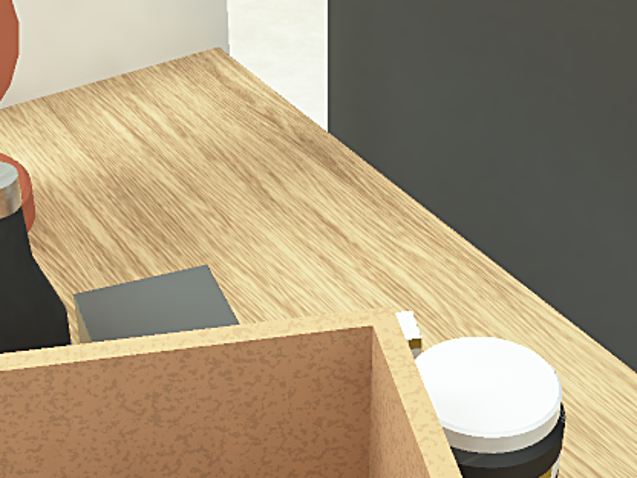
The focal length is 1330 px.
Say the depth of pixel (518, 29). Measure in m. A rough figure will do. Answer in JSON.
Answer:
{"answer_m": 1.13}
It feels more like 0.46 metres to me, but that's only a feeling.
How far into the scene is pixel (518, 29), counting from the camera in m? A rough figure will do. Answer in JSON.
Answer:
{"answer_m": 1.13}
